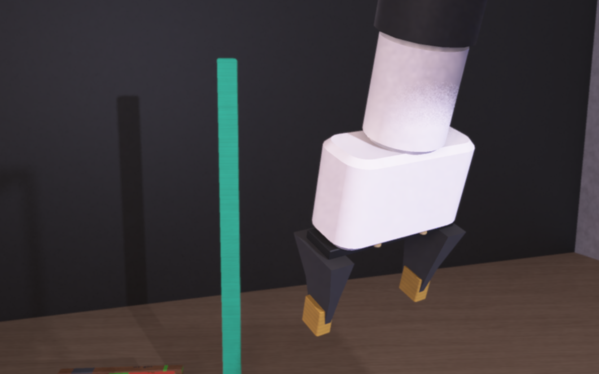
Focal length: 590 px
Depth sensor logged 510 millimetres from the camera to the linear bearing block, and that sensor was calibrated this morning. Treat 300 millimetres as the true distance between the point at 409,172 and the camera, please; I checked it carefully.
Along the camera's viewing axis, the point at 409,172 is 300 millimetres out.
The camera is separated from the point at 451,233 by 350 millimetres.
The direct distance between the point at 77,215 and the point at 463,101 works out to 2526 millimetres.
